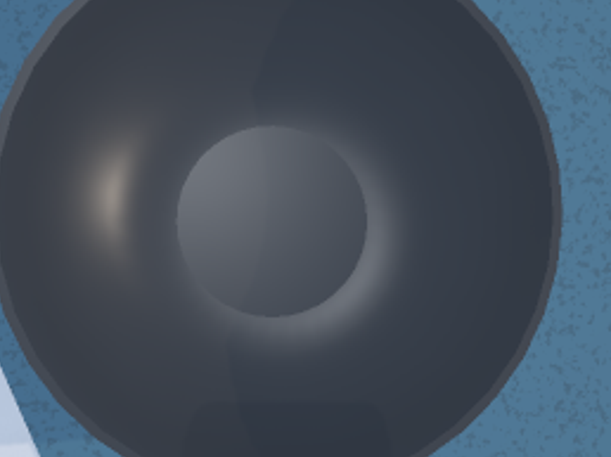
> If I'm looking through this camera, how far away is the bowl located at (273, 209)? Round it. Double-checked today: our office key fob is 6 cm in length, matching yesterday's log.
27 cm
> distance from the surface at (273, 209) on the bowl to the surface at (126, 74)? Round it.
7 cm
